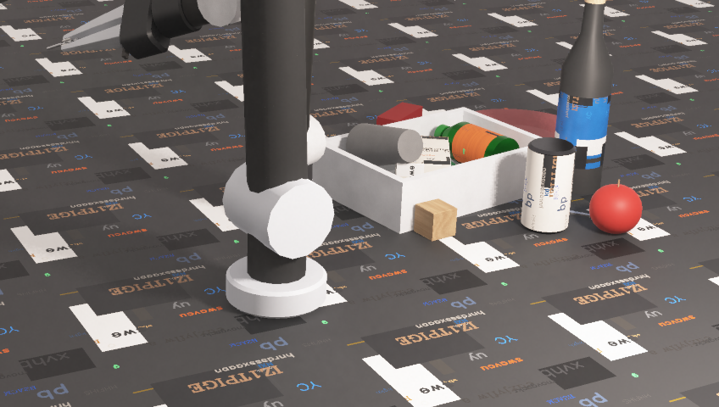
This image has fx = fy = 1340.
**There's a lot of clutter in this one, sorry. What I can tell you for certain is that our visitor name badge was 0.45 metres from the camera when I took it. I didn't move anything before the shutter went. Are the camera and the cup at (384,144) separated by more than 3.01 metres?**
No

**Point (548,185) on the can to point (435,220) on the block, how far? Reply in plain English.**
My estimate is 0.16 metres.

